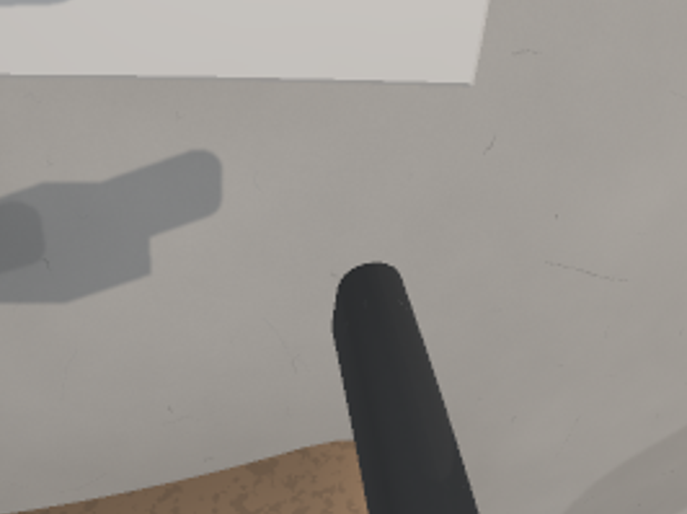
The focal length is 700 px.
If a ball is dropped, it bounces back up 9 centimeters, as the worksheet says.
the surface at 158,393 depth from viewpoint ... 17 centimeters
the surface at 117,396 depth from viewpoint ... 16 centimeters
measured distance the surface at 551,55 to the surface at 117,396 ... 12 centimeters
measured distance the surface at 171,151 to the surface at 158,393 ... 7 centimeters
